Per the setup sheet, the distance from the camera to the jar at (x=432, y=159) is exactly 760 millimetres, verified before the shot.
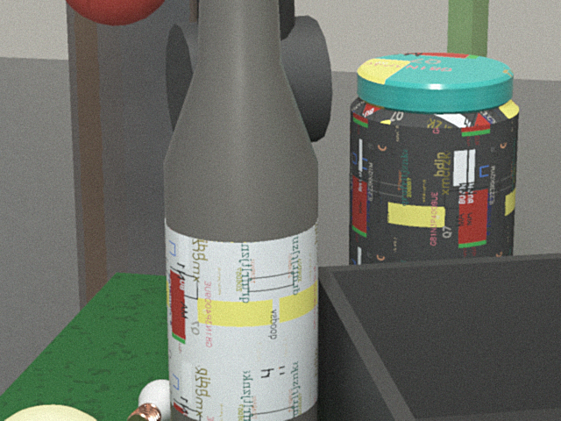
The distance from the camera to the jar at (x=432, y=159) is 760 millimetres.
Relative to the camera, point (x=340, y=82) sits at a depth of 5099 millimetres.
